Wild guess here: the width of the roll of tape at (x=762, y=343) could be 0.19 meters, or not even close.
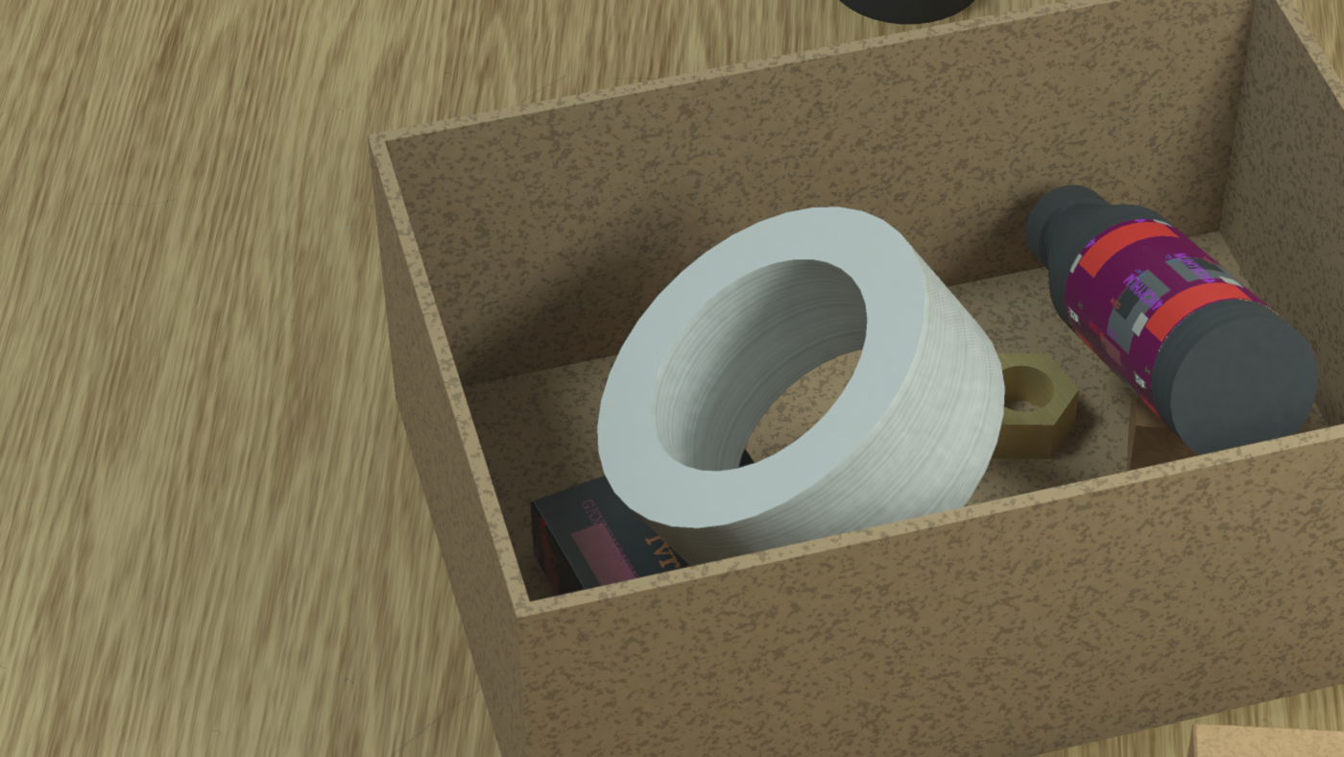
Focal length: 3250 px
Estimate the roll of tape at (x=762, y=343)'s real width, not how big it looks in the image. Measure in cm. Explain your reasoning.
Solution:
Distance: about 98.0 cm
Edge pixels: (598, 420), (986, 335)
Size in the image = sqrt((986 - 598)^2 + (420 - 335)^2) = 397 px
Physical size = distance * size in the image / focal length = 98.0 * 397 / 3250 = 12.0 cm
